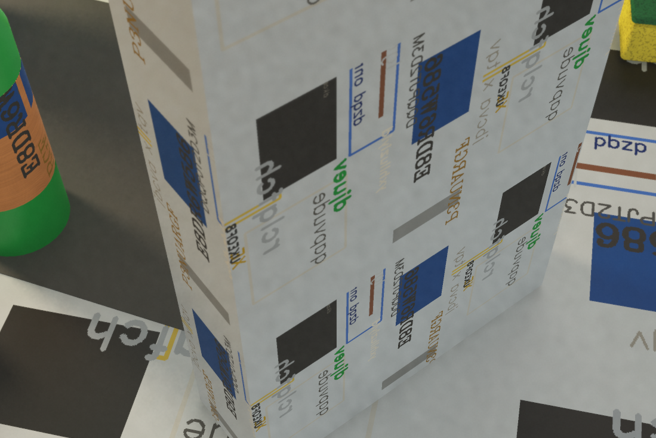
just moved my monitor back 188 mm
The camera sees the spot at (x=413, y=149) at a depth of 355 mm.
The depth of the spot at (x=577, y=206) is 573 mm.
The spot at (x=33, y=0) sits 695 mm from the camera.
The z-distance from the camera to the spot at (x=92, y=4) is 692 mm.
